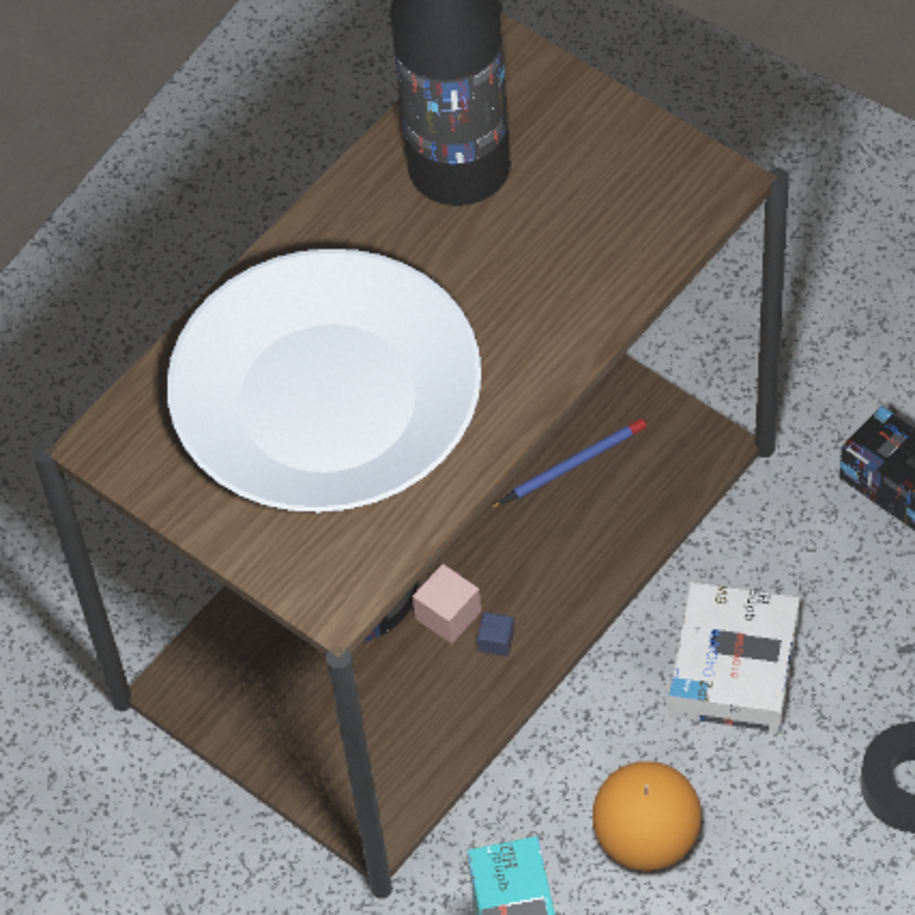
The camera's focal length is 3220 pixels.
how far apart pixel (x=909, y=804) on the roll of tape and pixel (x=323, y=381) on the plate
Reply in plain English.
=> Measured in 3D, the distance from pixel (x=909, y=804) on the roll of tape to pixel (x=323, y=381) on the plate is 0.46 meters.
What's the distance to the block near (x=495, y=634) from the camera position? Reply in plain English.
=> The block near (x=495, y=634) has a depth from the camera of 2.02 meters.
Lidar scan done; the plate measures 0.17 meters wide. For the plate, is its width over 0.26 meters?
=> no
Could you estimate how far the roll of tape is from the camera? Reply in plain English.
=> The range from the camera to the roll of tape is 1.95 meters.
